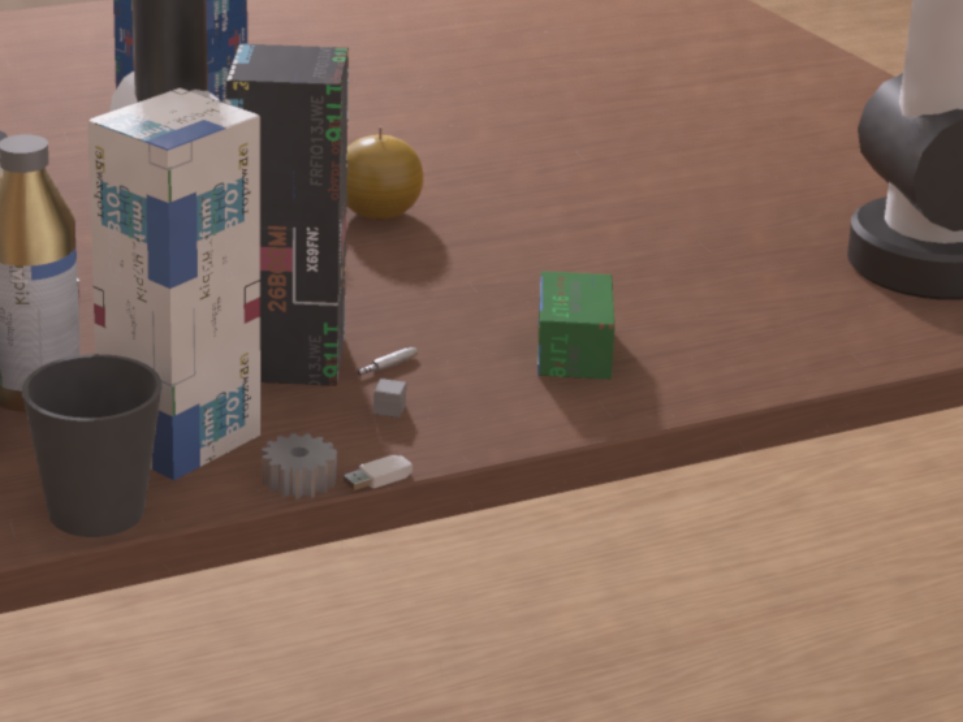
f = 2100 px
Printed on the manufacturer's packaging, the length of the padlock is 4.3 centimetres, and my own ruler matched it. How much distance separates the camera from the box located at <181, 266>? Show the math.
Real span: about 22.9 cm
Endpoints: (173, 91), (173, 480)
Span in the image = 480 - 91 = 389 px
Depth = focal length * real span / span in the image = 2100 * 22.9 / 389 = 123.6 cm
